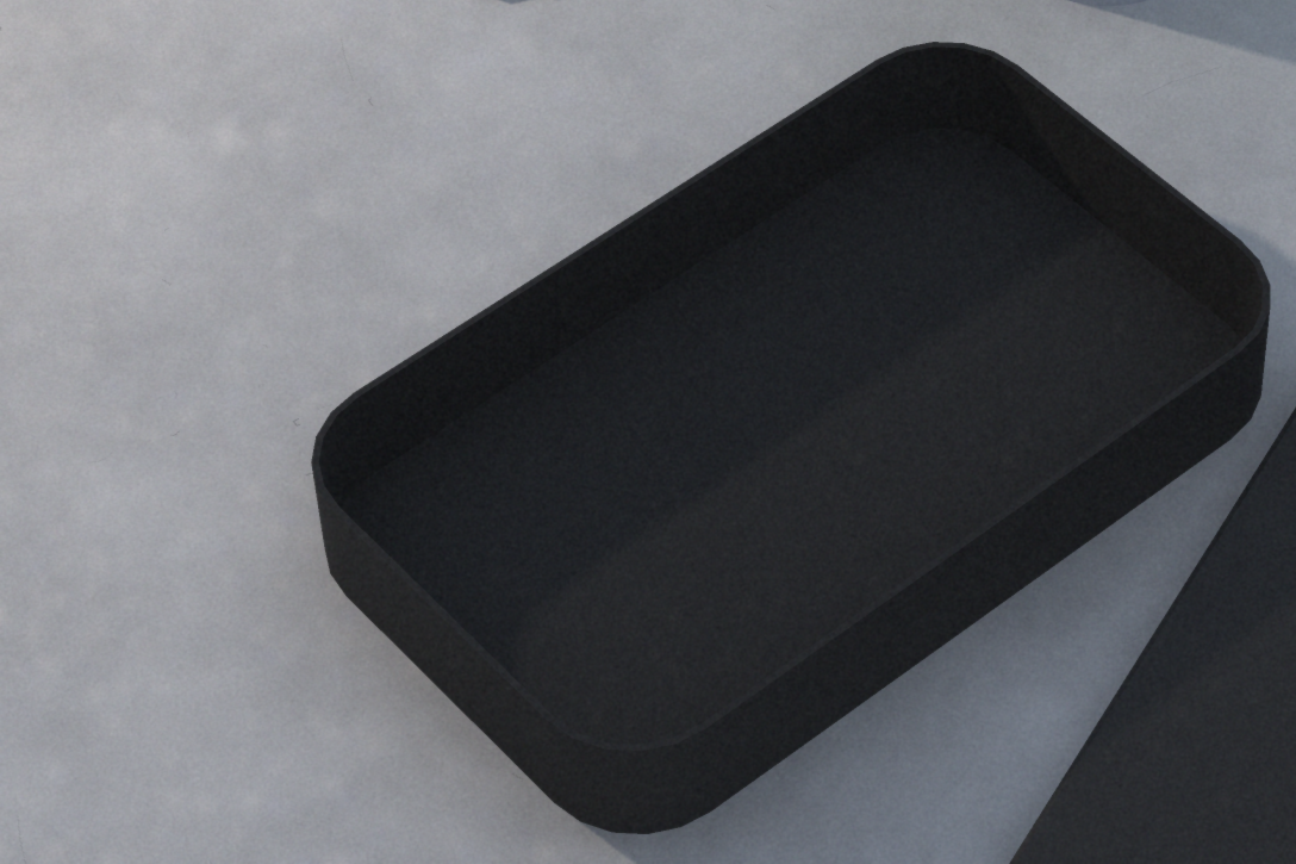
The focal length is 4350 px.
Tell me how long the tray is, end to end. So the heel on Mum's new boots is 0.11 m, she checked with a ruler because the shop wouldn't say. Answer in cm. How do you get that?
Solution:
Depth: about 119.3 cm
Opposite edges: (428, 676), (1143, 164)
Size in pixels = sqrt((1143 - 428)^2 + (676 - 164)^2) = 879 px
True size = depth * size in pixels / focal length = 119.3 * 879 / 4350 = 24.1 cm
